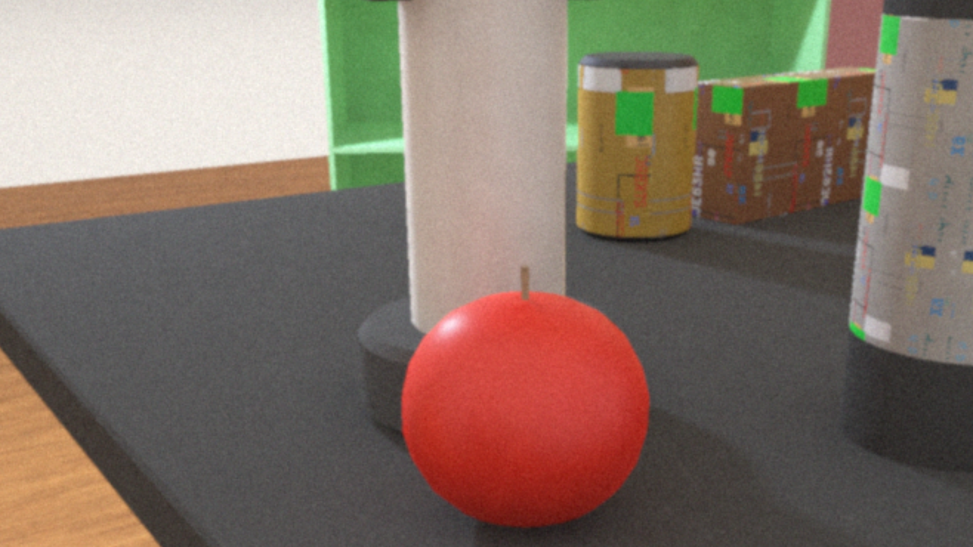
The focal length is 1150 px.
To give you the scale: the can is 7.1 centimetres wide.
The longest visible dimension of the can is 11.2 centimetres.
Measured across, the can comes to 7.1 centimetres.
